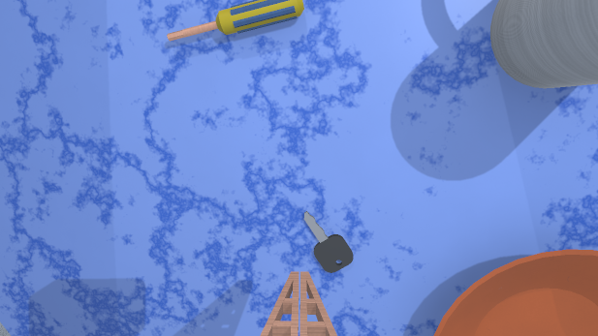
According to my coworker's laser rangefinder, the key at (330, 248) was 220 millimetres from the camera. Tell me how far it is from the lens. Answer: 220 millimetres
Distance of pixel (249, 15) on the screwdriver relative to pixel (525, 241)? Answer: about 215 millimetres
